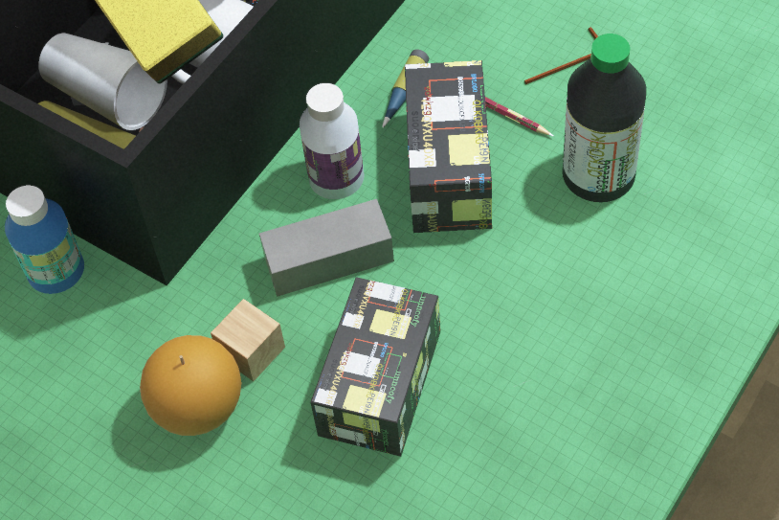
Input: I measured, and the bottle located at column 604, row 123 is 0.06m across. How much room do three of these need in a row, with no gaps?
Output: 0.18m
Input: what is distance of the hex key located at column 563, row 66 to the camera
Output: around 1.32m
